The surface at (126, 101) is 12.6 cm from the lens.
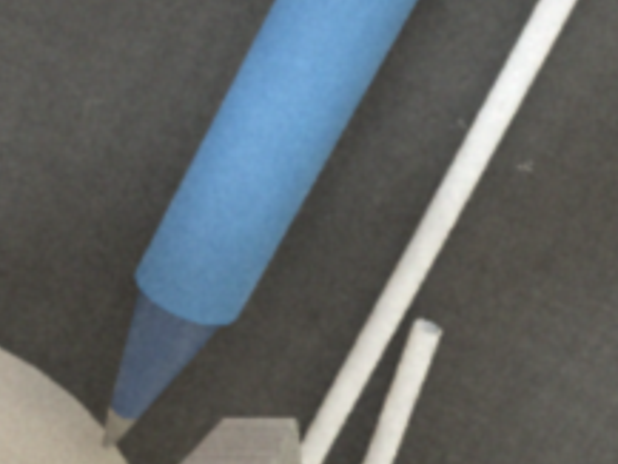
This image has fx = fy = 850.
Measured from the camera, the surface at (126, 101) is 12.6 cm away.
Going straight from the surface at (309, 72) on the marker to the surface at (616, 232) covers 5.3 cm.
